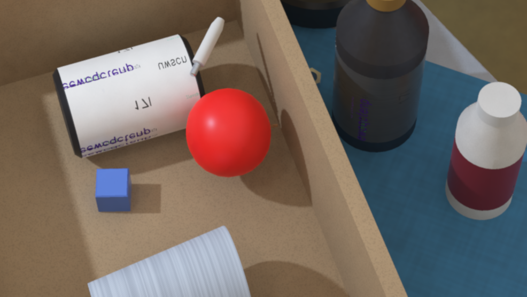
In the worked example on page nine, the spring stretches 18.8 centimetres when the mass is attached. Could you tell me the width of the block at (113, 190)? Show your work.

Distance ≈ 109.0 cm
Edge pixels: (95, 190), (131, 190)
Span in pixels = 131 − 95 = 36 px
Focal length ≈ 1410 px
True span = distance × span in pixels / focal length = 109.0 × 36 / 1410 = 2.8 cm
